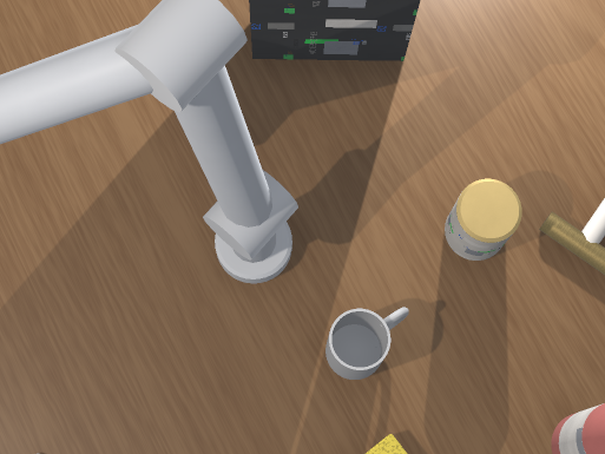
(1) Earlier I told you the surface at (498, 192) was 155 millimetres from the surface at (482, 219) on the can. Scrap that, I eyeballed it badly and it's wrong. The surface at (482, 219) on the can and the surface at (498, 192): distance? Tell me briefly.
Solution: I'd say 36 millimetres.
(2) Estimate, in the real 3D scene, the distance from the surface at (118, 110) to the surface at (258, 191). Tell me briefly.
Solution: Somewhere around 373 millimetres.
